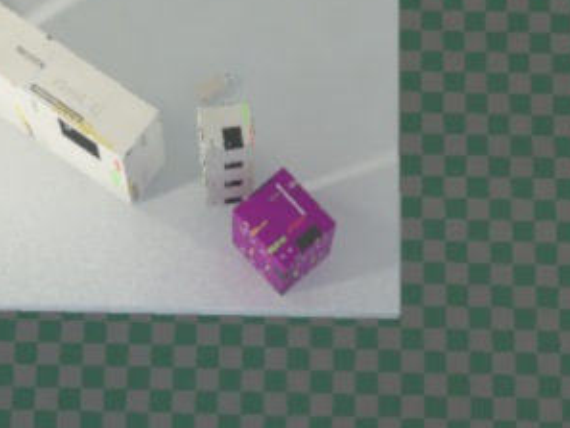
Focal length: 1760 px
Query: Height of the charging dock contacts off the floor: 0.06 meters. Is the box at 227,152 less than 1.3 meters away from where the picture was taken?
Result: No
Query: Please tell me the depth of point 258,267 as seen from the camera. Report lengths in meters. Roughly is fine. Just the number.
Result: 1.7
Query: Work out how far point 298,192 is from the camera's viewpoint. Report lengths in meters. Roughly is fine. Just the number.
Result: 1.6
